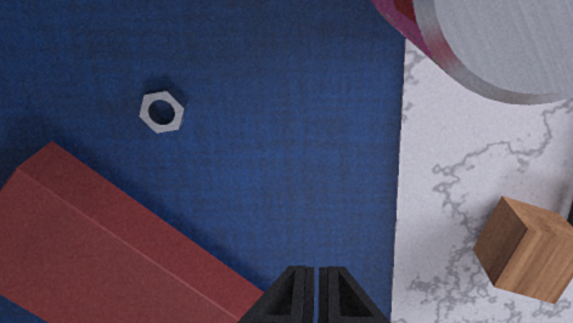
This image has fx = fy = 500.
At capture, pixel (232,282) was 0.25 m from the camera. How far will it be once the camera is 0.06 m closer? 0.19 m.
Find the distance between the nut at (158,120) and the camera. About 0.224 m.
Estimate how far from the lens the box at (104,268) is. About 0.223 m.
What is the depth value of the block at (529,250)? About 0.209 m.
